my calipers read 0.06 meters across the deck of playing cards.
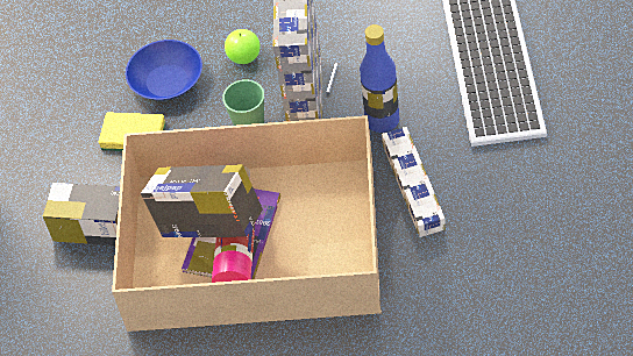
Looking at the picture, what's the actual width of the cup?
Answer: 0.07 meters.
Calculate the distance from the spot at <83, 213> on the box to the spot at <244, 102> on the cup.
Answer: 0.35 meters.
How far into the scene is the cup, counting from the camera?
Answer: 2.5 meters.
